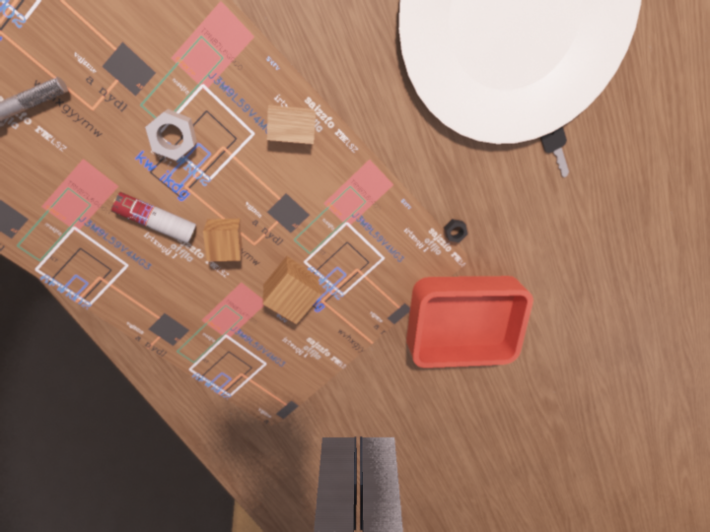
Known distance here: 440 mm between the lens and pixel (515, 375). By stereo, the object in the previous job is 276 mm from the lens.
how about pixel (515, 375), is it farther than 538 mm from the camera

no

